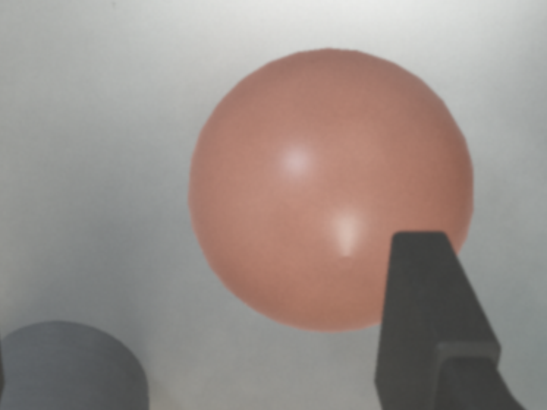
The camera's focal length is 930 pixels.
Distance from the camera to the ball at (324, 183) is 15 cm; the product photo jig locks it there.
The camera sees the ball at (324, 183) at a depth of 15 cm.
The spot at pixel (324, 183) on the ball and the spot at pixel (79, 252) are 8.1 cm apart.
